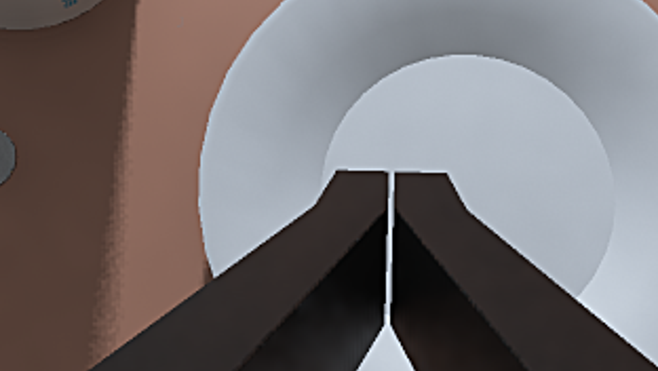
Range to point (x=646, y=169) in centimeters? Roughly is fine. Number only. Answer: 32
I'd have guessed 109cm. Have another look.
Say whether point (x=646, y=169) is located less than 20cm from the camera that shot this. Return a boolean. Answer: false
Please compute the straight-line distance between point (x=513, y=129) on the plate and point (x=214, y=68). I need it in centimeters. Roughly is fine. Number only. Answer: 10
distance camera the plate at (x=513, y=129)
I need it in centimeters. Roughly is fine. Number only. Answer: 33
